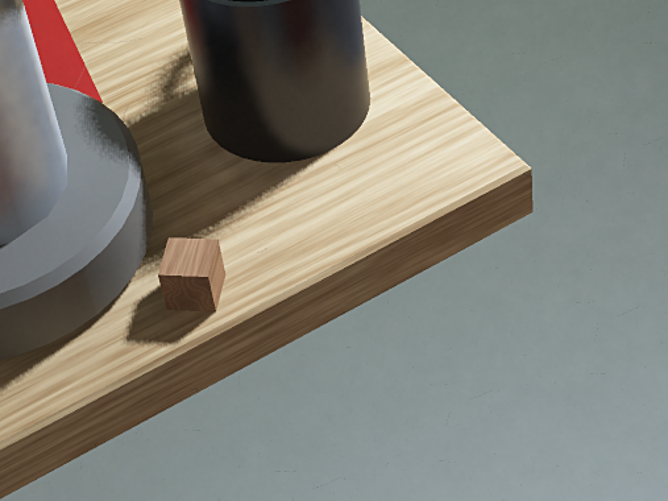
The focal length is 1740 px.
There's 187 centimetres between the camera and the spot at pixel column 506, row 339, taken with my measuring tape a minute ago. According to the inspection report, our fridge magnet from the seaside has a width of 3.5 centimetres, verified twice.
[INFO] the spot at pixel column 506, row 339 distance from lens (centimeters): 187
